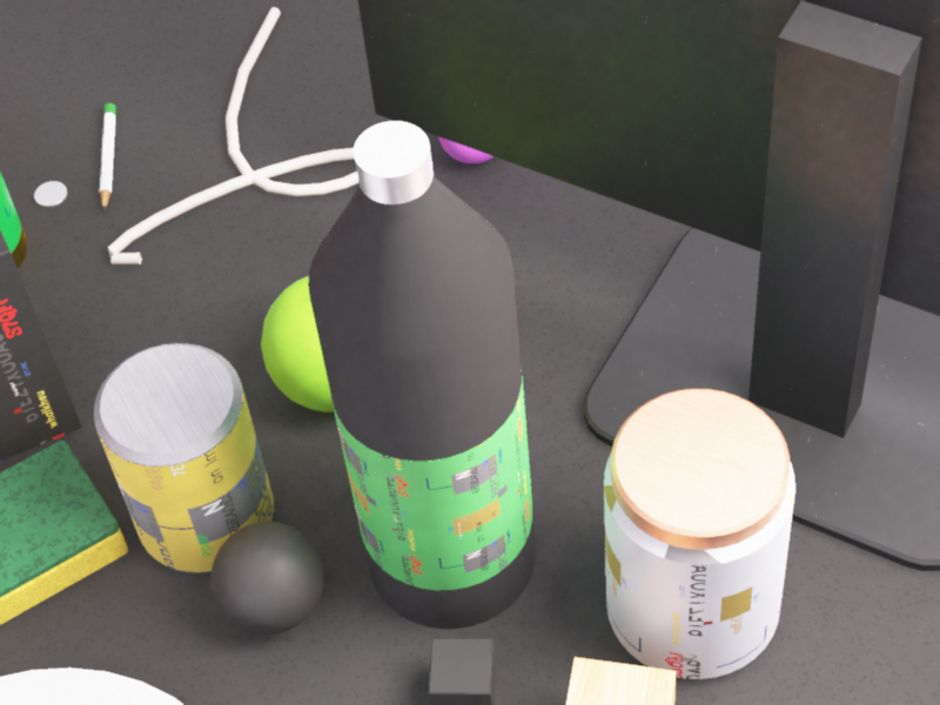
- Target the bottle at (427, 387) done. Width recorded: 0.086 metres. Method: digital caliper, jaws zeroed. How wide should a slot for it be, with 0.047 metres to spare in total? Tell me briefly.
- That would be 0.133 metres.
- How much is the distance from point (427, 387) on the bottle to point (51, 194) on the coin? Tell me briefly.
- Straight line: 0.457 metres.
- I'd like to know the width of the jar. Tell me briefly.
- 0.085 metres
